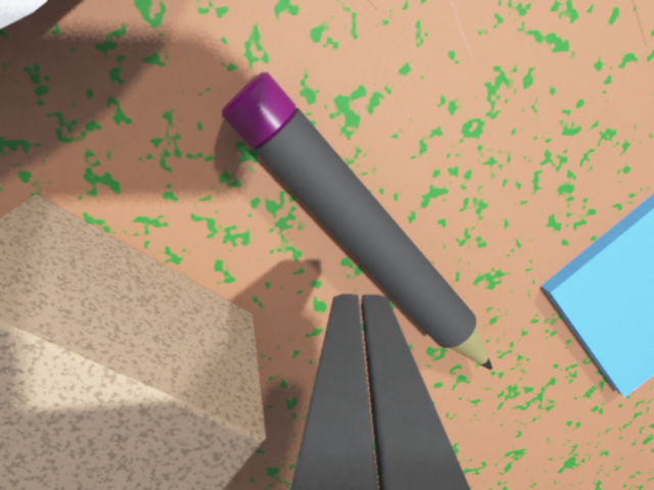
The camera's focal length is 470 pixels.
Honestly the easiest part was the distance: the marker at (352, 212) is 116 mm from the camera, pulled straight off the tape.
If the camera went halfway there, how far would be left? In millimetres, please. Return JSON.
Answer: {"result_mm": 58}
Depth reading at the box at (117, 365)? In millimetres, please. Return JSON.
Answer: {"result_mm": 81}
